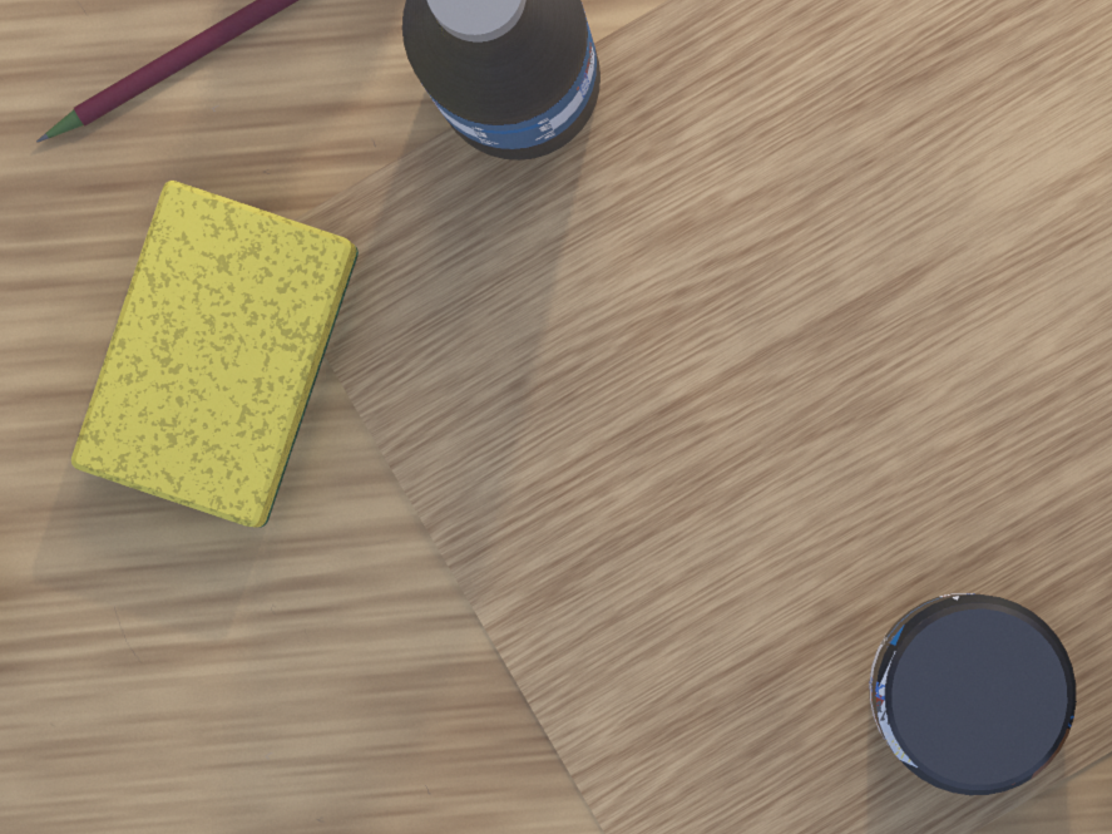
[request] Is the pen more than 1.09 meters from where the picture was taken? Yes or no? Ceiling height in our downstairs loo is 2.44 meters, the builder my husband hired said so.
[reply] Yes.
